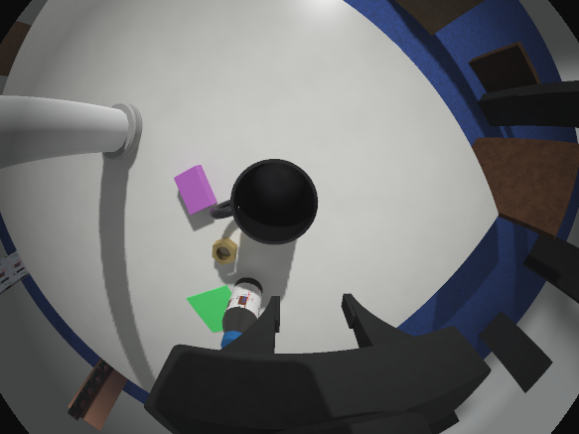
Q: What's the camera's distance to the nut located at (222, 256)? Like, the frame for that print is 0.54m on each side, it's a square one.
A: The camera is 0.286m from the nut located at (222, 256).
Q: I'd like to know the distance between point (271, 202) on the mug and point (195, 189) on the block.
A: ~0.101m
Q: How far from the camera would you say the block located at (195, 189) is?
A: It's roughly 0.247m from the lens.
